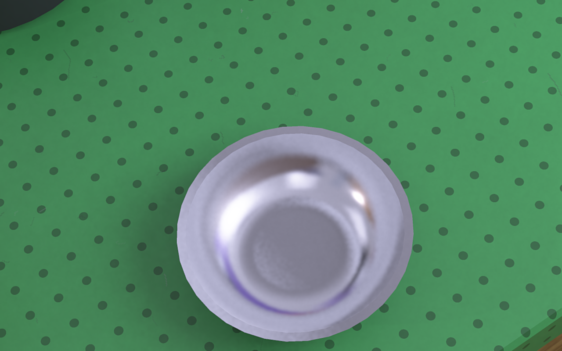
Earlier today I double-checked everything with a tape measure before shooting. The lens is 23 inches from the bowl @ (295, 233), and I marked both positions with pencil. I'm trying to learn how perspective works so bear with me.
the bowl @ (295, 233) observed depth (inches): 23
